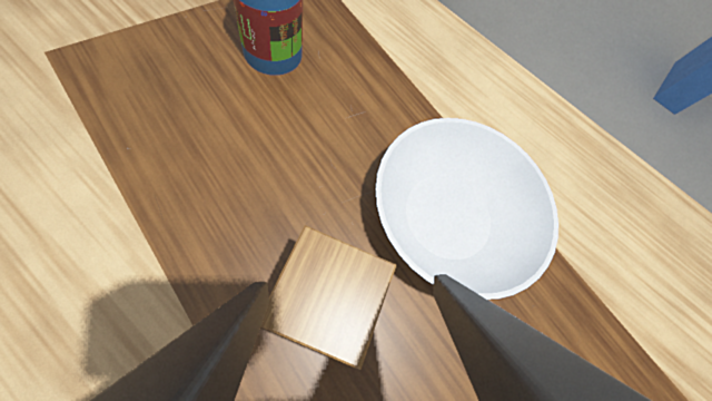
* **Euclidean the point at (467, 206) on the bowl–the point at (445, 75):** 13cm
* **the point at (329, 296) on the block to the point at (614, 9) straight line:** 222cm
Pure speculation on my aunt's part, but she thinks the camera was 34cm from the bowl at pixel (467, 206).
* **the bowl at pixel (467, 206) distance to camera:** 24cm
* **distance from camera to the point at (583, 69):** 141cm
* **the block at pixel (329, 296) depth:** 15cm
